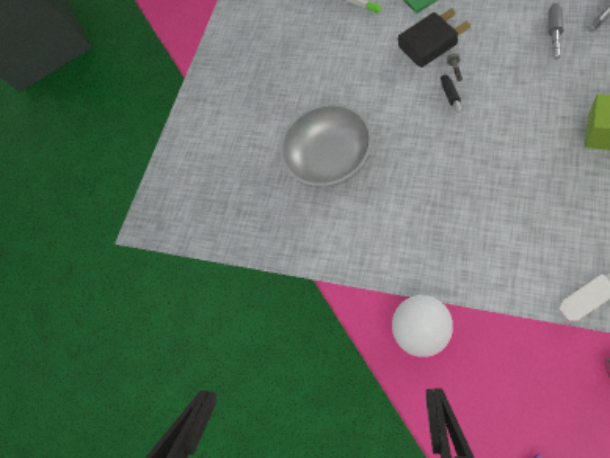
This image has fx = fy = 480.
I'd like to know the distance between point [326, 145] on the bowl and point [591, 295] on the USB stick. 9.7 inches
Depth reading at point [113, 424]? 50.3 inches
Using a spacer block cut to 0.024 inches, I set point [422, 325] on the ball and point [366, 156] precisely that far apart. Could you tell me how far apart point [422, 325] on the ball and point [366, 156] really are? I think there's been a mix-up: it looks like 5.9 inches, not 0.024 inches.
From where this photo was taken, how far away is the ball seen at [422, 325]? 12.4 inches
